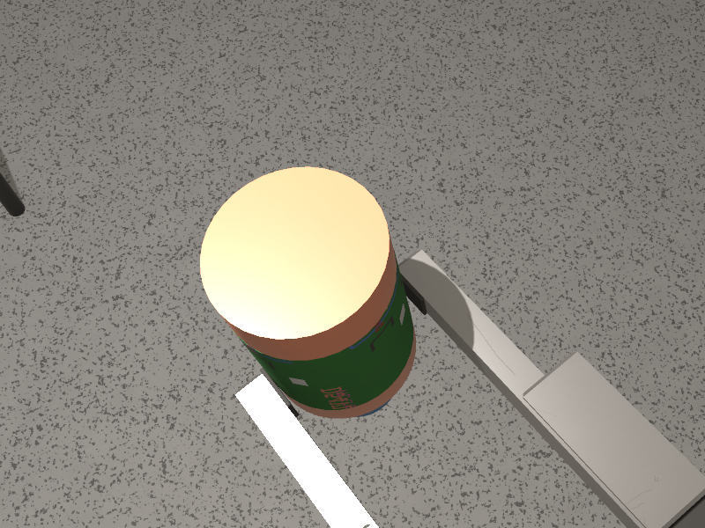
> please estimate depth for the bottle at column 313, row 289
18.9 centimetres
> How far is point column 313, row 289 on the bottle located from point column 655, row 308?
121.9 centimetres
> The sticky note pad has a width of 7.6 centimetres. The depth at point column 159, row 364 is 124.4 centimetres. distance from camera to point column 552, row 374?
21.4 centimetres
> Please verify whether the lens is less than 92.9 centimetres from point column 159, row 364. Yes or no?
no
